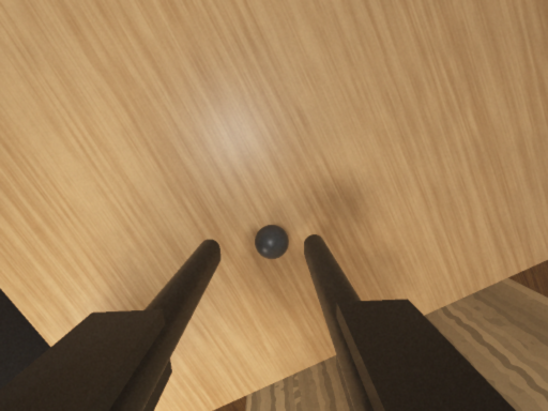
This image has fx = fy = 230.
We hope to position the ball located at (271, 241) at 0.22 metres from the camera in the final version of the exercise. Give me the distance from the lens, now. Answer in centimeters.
24.6
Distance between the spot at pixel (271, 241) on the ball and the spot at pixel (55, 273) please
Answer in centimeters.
28
